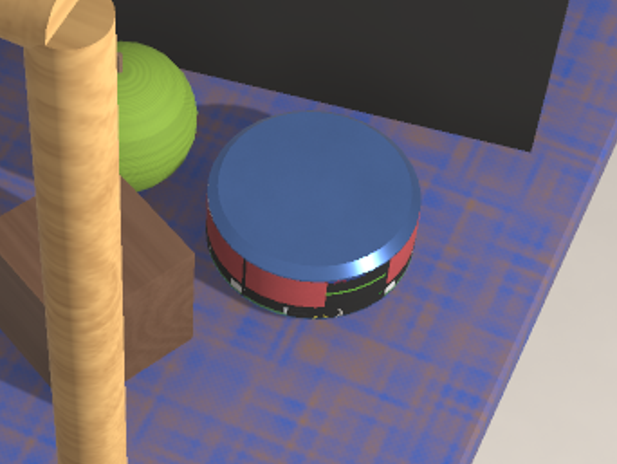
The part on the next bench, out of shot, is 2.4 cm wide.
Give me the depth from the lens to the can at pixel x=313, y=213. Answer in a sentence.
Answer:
The can at pixel x=313, y=213 has a depth from the camera of 76.8 cm.
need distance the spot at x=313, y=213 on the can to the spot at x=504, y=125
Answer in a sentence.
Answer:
A string stretched from the spot at x=313, y=213 on the can to the spot at x=504, y=125 would measure 10.8 cm.
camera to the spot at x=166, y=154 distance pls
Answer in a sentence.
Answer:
The spot at x=166, y=154 sits 78.1 cm from the camera.
